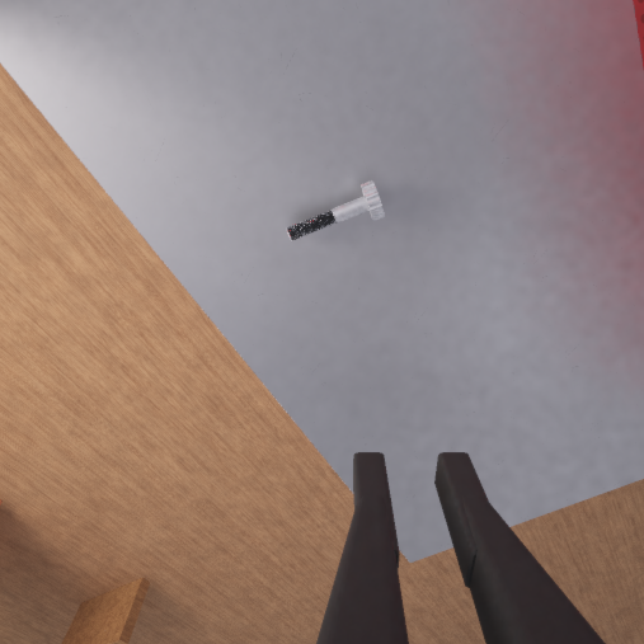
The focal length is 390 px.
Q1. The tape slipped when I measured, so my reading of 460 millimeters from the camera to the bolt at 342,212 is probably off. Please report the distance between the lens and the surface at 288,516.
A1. 1620 millimeters

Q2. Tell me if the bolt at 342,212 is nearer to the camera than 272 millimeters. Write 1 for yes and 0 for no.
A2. 0

